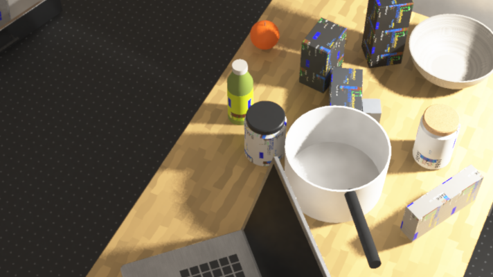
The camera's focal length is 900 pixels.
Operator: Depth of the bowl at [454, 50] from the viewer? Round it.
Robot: 7 feet.
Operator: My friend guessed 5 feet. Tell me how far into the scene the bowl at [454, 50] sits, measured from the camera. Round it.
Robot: 7 feet.
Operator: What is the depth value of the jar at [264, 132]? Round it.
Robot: 6 feet.
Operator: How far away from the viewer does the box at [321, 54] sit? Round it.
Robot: 6 feet.
